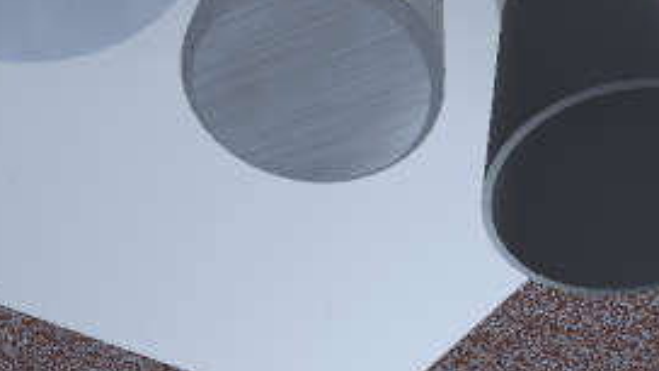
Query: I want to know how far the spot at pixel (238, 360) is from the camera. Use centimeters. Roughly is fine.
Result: 50
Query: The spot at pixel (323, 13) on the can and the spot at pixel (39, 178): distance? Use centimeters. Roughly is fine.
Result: 25
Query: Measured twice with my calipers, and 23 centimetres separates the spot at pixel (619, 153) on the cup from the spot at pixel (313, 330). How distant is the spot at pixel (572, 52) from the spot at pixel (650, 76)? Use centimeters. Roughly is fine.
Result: 3
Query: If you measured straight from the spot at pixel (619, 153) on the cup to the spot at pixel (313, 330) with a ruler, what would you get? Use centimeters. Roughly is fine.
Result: 23
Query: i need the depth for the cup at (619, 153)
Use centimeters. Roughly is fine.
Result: 32
